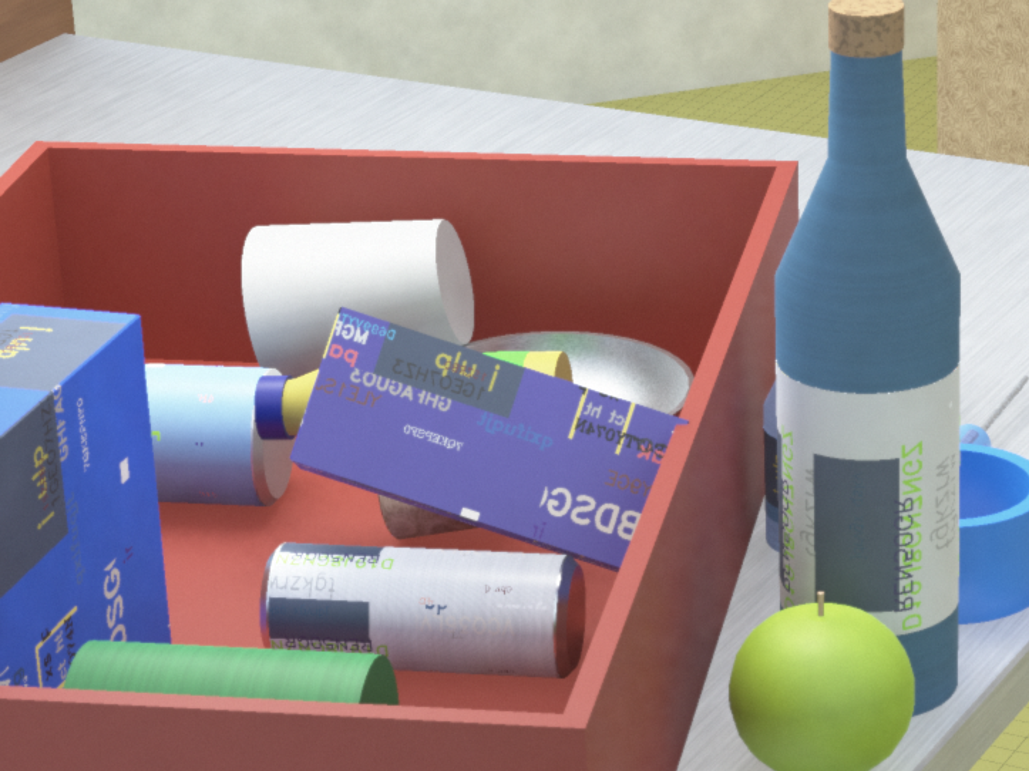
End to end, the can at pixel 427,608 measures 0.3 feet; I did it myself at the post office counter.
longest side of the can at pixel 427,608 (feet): 0.3
